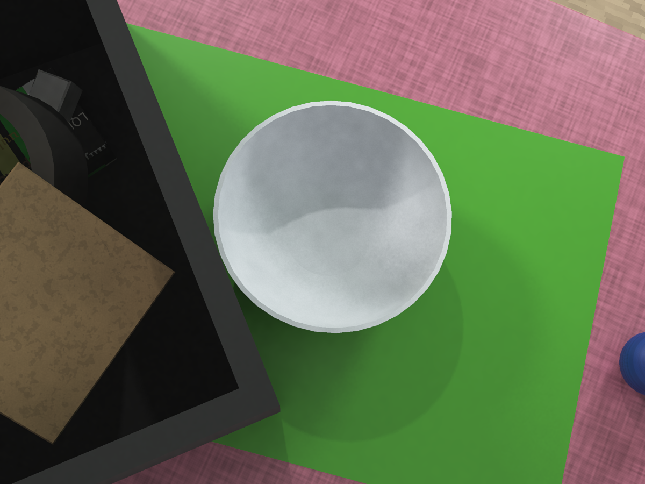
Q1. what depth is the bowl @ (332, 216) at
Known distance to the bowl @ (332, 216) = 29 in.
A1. 29 in.

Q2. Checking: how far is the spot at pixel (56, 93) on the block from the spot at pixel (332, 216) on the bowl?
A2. 9.9 in.

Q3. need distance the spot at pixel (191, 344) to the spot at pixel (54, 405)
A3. 8.3 in.

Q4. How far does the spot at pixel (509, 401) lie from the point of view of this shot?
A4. 28.2 in.

